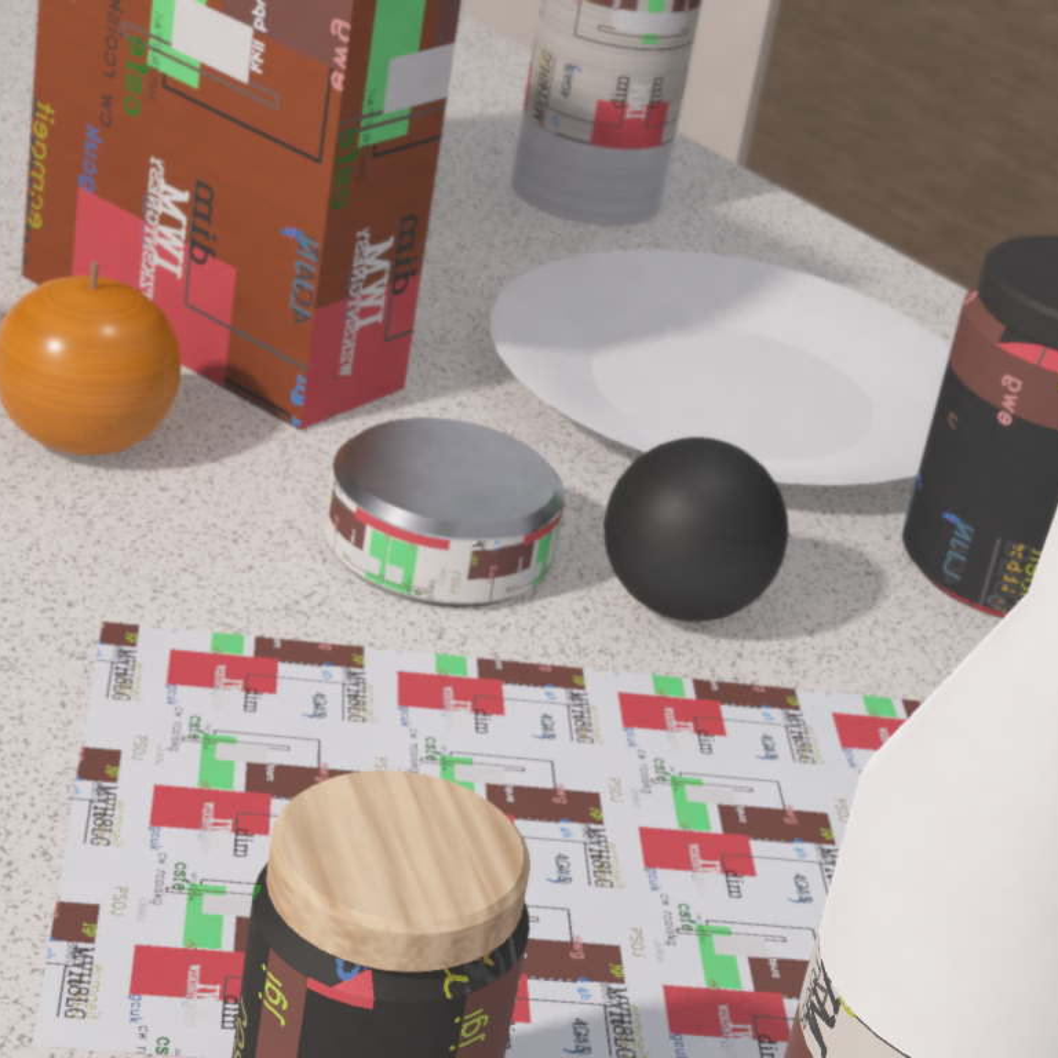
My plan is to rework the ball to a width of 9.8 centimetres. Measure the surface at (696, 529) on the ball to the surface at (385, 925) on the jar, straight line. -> ~32.6 centimetres.
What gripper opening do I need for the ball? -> ~6.5 centimetres.
